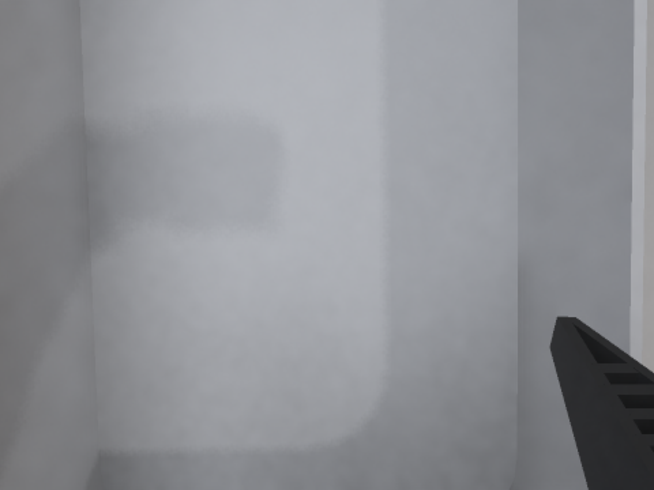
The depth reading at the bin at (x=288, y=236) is 7.4in.
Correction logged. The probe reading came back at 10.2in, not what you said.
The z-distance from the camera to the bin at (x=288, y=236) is 10.2in.
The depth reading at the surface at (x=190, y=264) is 10.2in.
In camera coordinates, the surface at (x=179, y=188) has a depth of 10.1in.
